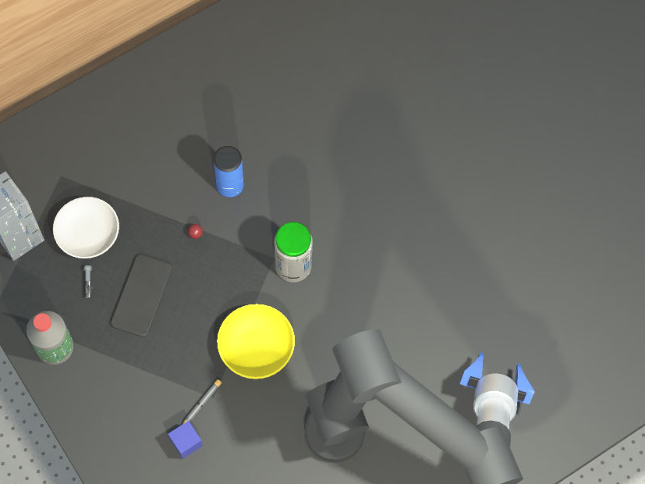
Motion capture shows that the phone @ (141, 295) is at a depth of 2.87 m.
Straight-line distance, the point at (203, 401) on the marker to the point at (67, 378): 0.26 m.
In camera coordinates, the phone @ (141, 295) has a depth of 2.87 m.
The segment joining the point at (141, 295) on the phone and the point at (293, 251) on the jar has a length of 0.32 m.
